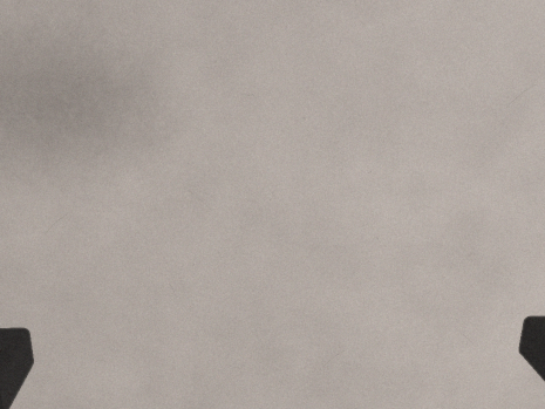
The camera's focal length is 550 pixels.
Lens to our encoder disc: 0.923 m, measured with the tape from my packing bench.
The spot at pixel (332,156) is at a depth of 0.248 m.
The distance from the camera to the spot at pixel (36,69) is 0.226 m.
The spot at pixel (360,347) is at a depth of 0.283 m.
